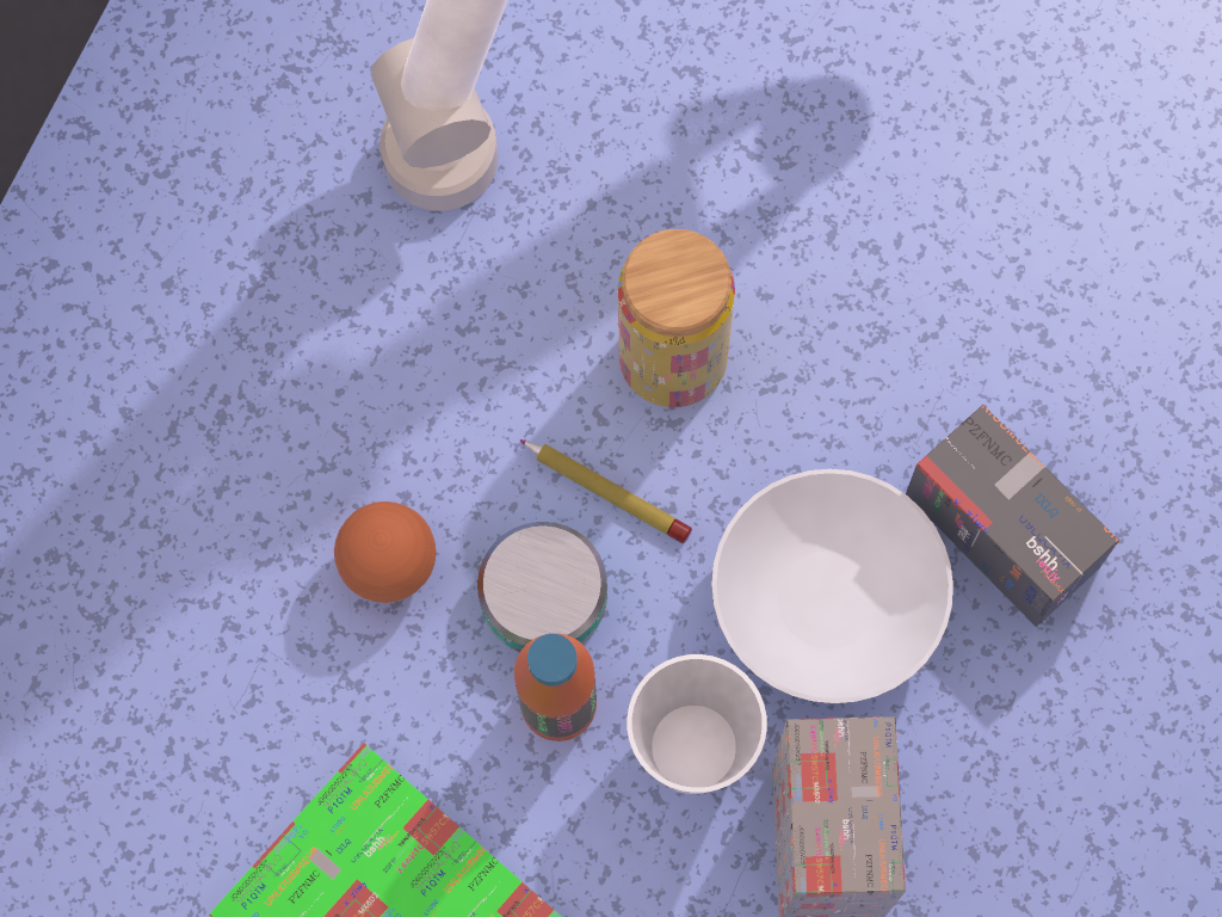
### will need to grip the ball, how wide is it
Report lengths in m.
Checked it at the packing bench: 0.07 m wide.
0.07 m.

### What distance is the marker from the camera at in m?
Around 1.83 m.

